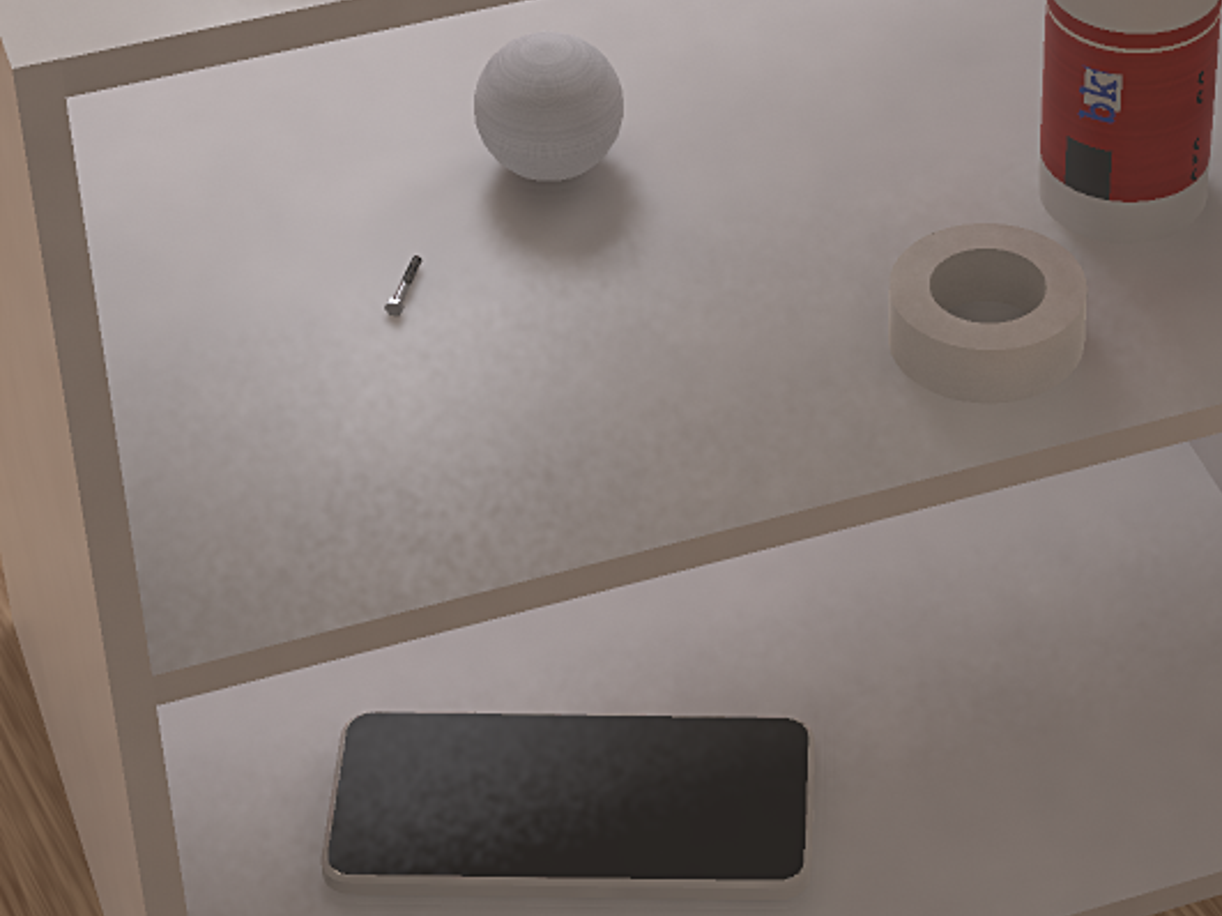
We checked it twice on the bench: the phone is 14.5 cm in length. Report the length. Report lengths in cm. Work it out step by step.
Physical size ≈ 14.5 cm (as stated)
No estimate is needed, so the answer is 14.5 cm.
